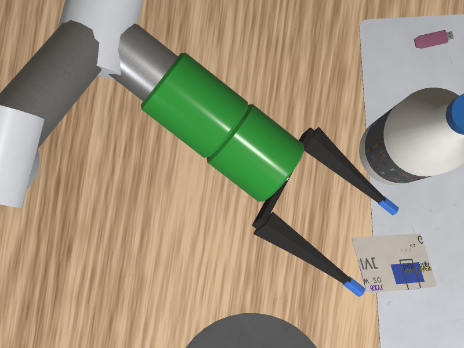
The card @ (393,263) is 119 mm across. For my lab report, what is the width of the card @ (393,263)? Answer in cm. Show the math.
Physical size = 11.9 cm, as given
There's nothing to calculate: the width is 11.9 cm.
